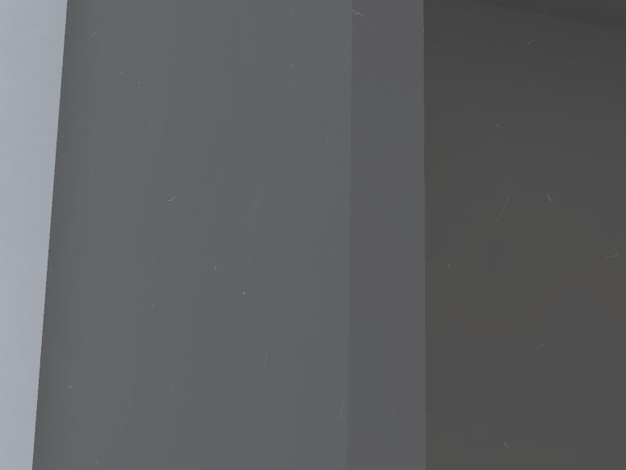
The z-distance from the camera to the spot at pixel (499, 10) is 0.46 metres.
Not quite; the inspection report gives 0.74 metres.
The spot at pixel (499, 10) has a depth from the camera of 0.74 metres.
